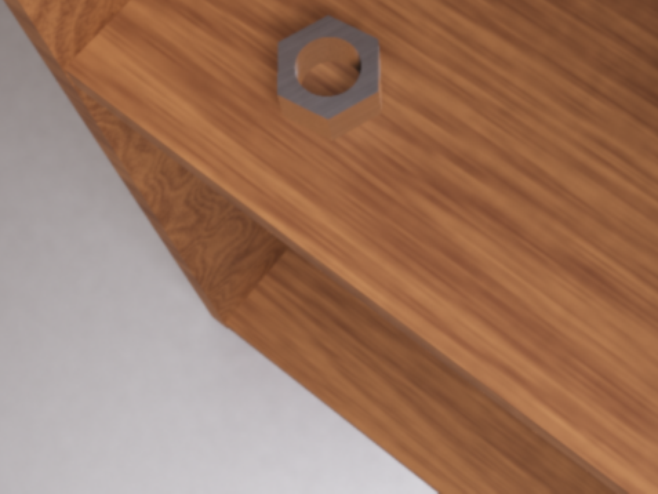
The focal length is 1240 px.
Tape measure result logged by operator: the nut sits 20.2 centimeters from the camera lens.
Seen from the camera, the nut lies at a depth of 20.2 centimeters.
